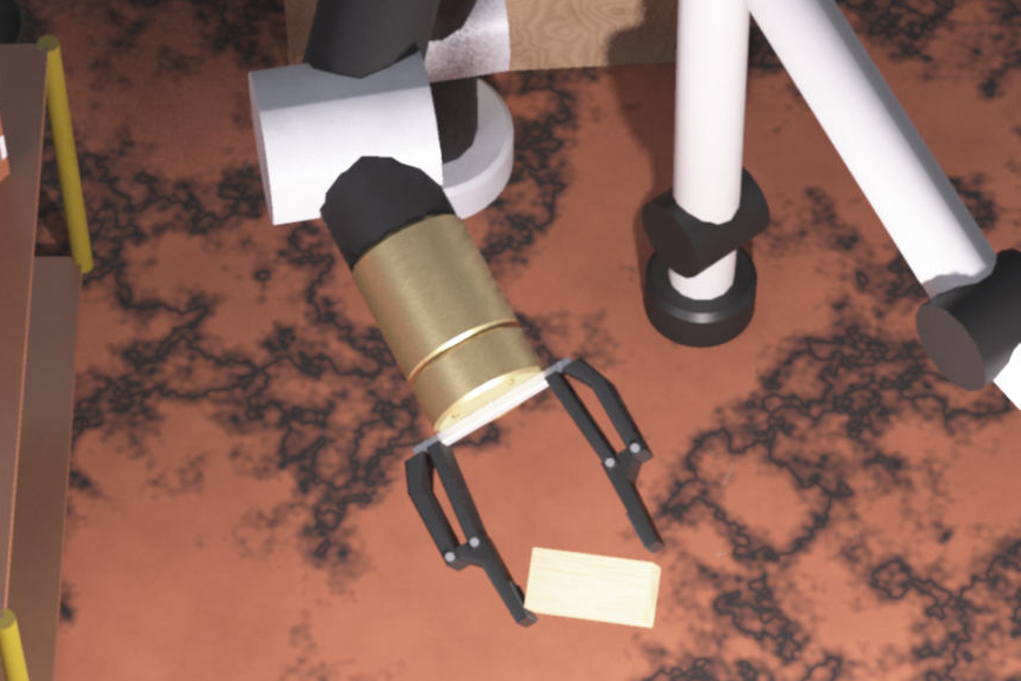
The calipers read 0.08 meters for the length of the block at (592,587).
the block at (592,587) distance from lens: 2.24 meters
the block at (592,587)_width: 0.04 meters
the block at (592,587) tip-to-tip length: 0.08 meters
